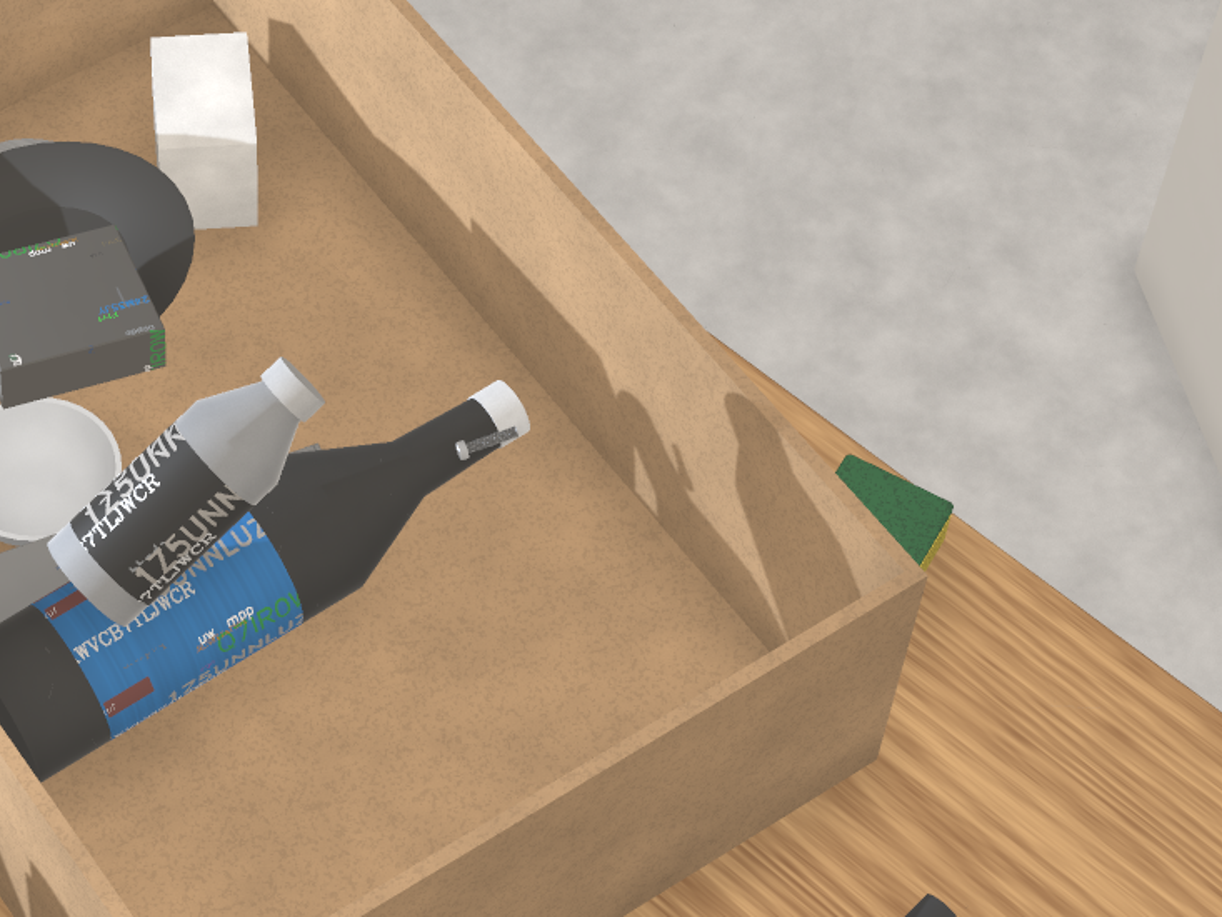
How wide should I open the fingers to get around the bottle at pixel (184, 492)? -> Somewhere near 0.05 meters.
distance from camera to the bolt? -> Estimated at 1.73 meters.
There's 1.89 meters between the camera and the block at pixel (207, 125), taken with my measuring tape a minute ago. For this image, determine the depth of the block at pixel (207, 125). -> The depth is 1.89 meters.
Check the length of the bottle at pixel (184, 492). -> 0.14 meters.
